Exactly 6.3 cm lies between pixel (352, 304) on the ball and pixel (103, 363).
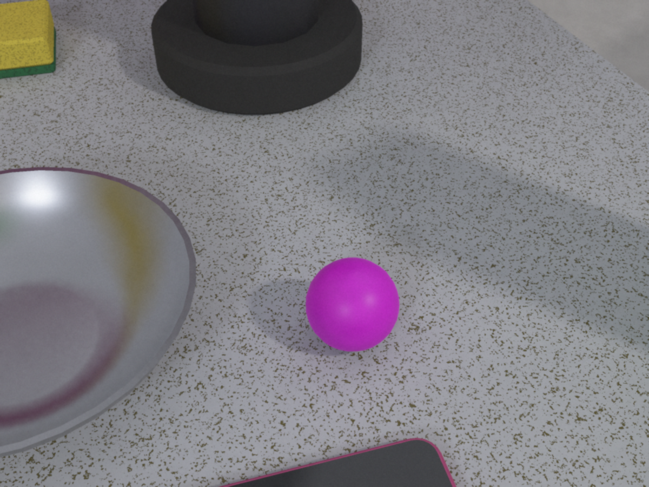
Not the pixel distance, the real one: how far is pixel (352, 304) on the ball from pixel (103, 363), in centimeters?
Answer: Straight line: 6.3 cm.
